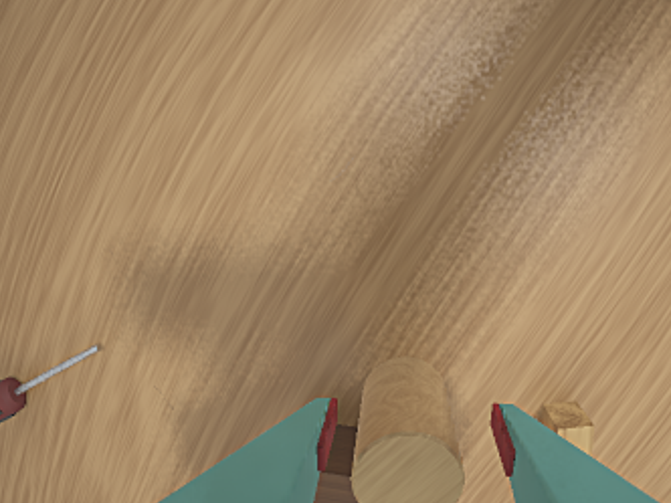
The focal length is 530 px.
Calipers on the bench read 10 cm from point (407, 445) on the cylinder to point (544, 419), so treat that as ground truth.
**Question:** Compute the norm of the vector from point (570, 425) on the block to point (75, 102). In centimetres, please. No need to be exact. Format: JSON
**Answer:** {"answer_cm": 27}

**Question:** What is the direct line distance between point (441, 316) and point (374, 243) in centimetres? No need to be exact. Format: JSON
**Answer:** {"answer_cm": 4}

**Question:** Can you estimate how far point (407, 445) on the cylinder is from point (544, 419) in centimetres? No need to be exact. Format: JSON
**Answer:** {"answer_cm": 10}

